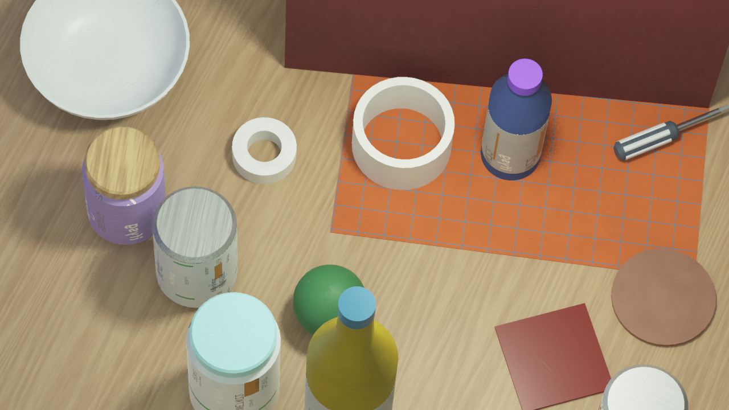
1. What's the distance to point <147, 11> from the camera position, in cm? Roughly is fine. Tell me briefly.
The scene depth at point <147, 11> is 272 centimetres.
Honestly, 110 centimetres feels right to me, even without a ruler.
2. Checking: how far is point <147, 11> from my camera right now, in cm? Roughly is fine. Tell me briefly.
Point <147, 11> sits 272 centimetres from the camera.
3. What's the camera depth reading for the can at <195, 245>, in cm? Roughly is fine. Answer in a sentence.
Measured from the camera, the can at <195, 245> is 252 centimetres away.
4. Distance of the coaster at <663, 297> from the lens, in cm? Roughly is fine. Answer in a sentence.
The distance between the lens and the coaster at <663, 297> is 263 centimetres.
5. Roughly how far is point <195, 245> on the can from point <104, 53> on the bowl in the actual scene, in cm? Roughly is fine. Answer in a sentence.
Taking depth into account, point <195, 245> on the can and point <104, 53> on the bowl are 28 centimetres apart.
